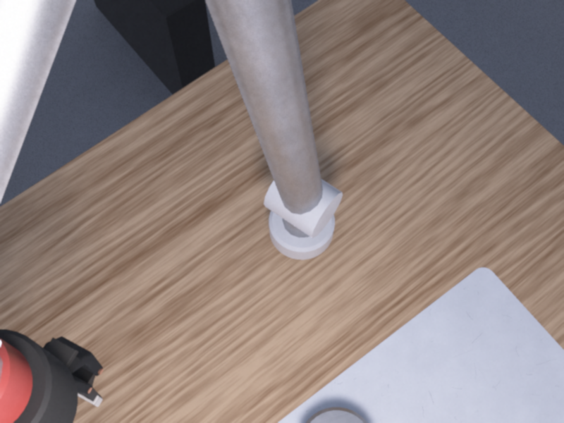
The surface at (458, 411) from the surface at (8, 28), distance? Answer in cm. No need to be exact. Around 69 centimeters
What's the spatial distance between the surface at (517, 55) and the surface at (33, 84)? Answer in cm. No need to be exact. Around 207 centimeters
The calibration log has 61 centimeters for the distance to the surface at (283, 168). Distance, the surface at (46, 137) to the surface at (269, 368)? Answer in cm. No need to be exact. Around 142 centimeters
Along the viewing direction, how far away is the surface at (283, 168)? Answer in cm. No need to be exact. 61 centimeters
